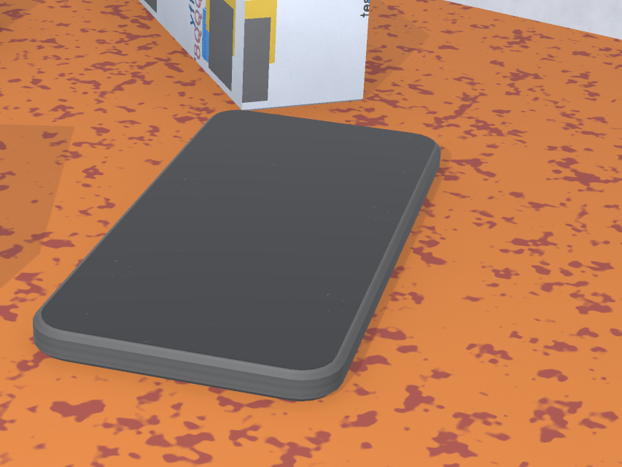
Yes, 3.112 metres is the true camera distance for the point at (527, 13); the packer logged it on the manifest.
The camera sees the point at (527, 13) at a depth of 3.112 metres.
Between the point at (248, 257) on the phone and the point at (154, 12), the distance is 0.231 metres.
